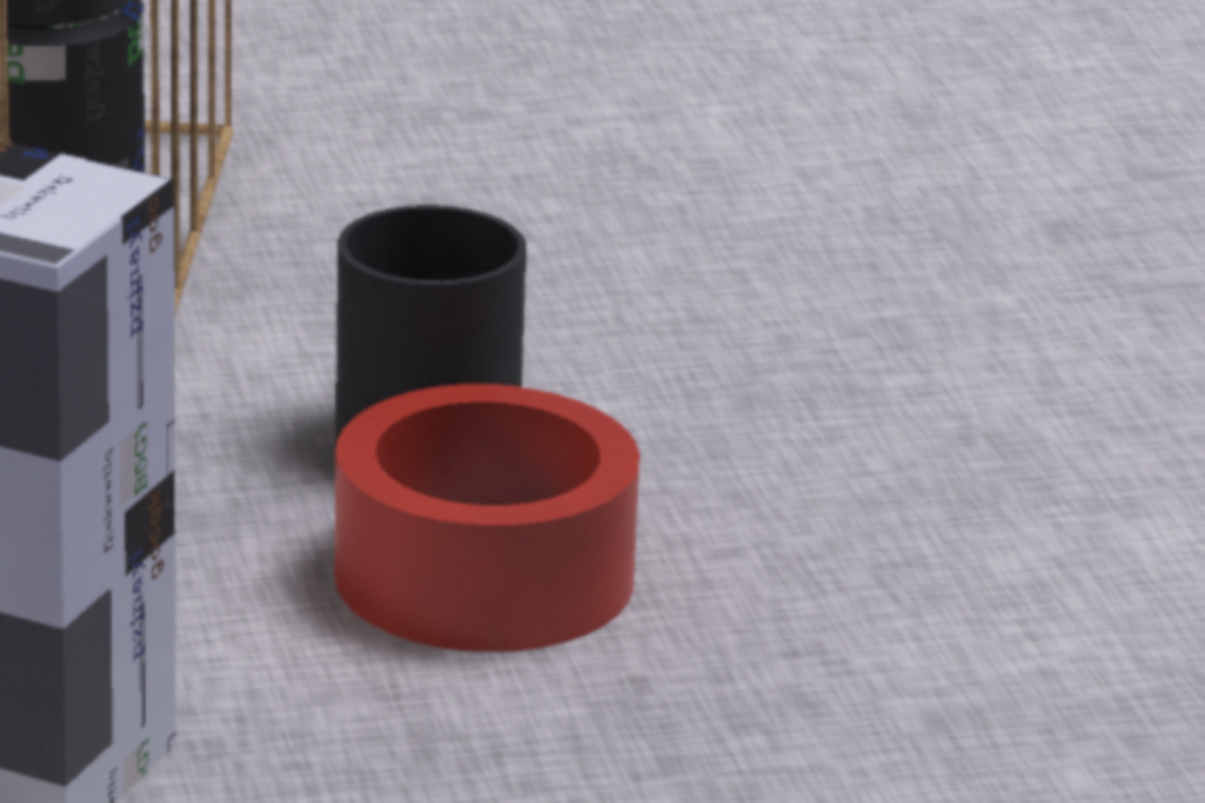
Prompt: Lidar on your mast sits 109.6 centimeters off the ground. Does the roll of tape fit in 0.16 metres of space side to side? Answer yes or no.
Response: Yes

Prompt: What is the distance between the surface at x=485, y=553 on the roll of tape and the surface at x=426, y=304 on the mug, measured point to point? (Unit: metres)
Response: That's roughly 0.13 metres.

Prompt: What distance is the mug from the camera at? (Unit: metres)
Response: It's 1.6 metres away.

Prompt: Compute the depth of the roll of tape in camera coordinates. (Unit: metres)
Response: I'd estimate 1.51 metres.

